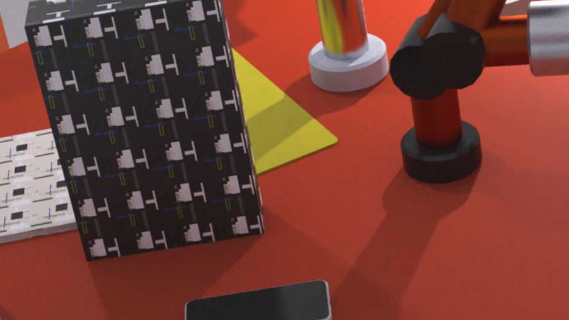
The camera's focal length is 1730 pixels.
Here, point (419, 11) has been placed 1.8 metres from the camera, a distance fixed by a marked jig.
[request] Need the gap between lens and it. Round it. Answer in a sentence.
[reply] That's 1.8 metres.
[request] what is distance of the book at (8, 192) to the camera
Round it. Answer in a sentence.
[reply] The depth is 1.6 metres.
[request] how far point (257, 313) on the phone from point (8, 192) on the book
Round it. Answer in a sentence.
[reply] I get 0.3 metres.
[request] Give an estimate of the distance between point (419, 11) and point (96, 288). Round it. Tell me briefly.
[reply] Straight line: 0.5 metres.
